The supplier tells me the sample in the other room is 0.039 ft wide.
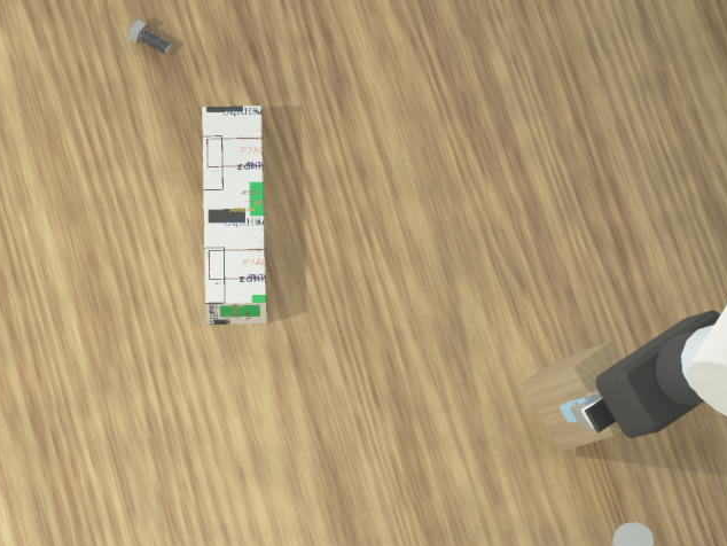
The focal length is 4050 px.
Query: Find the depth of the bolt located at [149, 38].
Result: about 11.4 ft
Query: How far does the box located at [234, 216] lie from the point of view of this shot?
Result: about 11 ft
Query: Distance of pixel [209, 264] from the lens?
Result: about 10.9 ft
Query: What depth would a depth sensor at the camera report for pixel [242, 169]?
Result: about 11.1 ft
